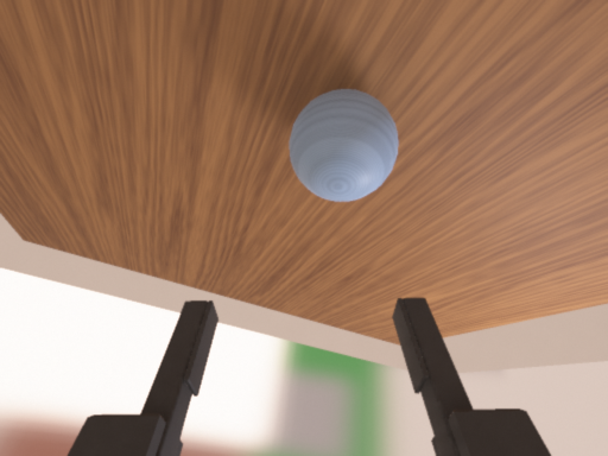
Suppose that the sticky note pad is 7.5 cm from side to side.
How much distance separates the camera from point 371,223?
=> 27 cm
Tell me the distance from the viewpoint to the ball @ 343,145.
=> 13.4 cm
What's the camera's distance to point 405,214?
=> 25.2 cm
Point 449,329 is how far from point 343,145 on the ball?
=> 46.8 cm
